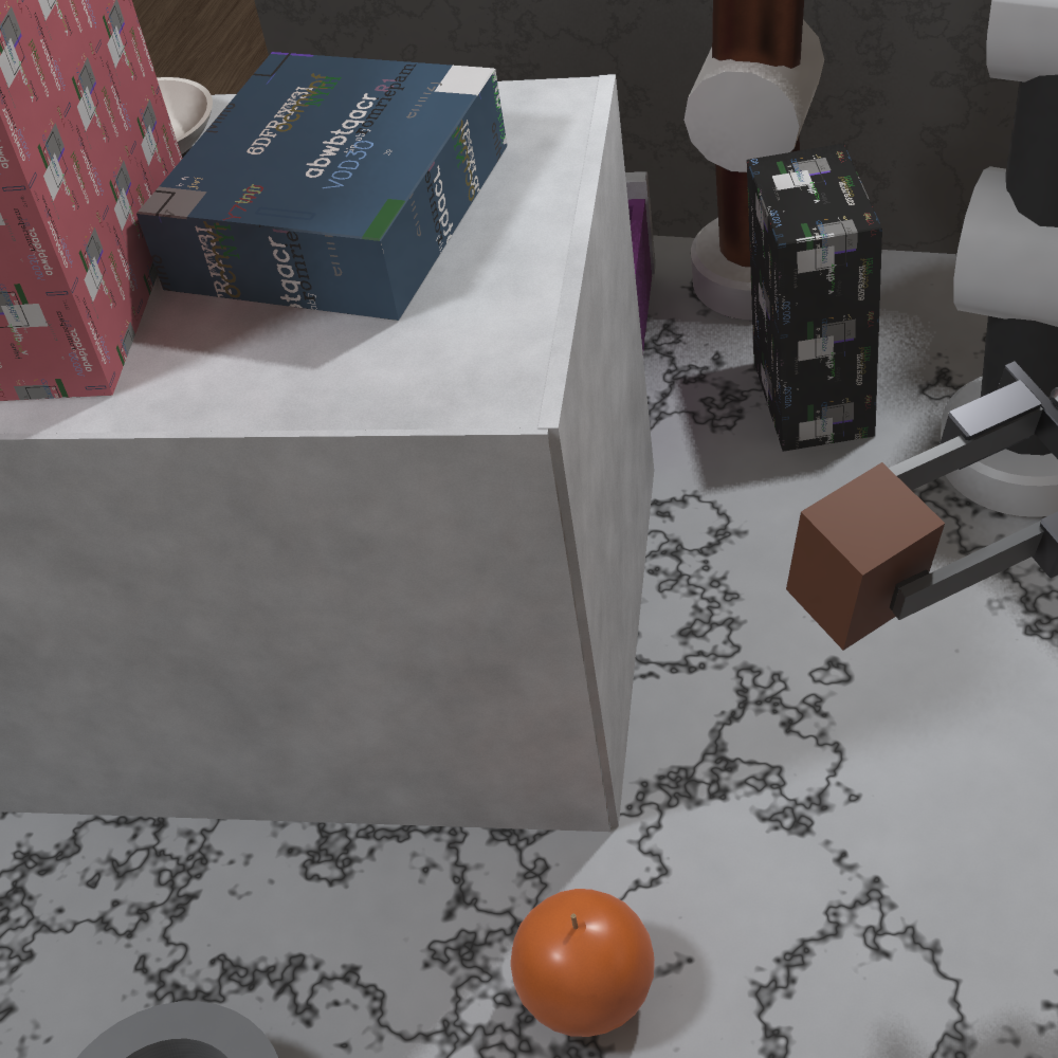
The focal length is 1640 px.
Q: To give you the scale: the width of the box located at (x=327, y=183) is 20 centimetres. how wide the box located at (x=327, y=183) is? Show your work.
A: Physical size = 20.0 cm (given)
No estimate is needed, so the answer is 20.0 cm.
